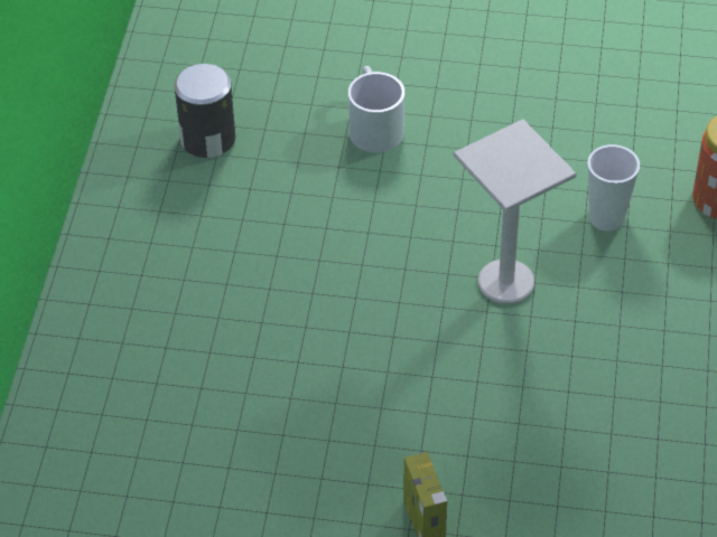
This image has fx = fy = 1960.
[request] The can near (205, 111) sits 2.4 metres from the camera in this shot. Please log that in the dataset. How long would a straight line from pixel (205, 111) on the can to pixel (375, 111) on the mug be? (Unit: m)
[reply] 0.21 metres.
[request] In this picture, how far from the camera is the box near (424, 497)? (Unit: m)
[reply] 2.04 metres.
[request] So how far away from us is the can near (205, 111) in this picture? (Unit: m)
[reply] 2.4 metres.
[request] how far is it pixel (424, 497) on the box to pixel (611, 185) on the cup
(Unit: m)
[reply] 0.49 metres.
